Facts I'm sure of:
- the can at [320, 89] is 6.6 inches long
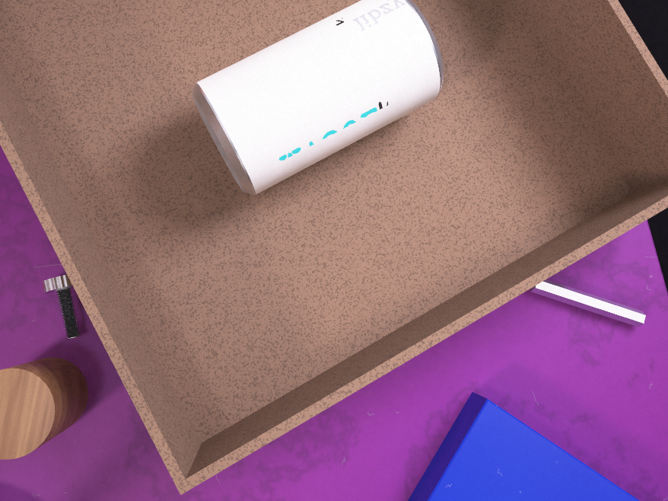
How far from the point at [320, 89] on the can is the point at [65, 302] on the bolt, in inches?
9.6
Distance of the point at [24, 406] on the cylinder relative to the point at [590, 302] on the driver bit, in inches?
16.5
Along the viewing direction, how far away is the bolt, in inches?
19
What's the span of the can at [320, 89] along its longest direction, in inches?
6.6
